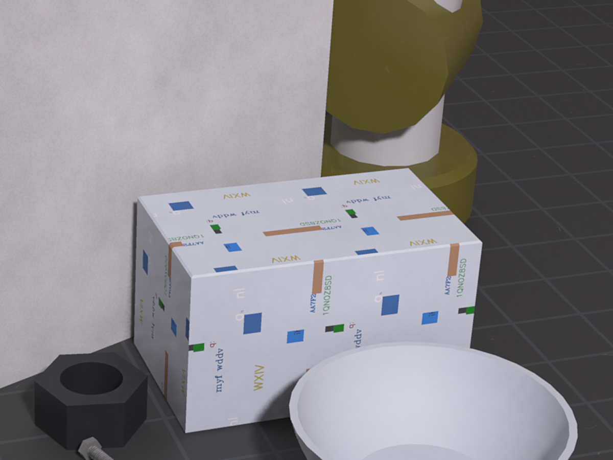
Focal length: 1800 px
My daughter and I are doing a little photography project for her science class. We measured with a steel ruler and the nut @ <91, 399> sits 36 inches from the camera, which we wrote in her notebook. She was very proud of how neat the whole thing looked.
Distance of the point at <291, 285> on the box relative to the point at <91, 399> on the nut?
4.6 inches
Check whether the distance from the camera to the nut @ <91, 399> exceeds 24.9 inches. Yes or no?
yes
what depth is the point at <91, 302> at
39.1 inches
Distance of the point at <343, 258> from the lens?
36.5 inches
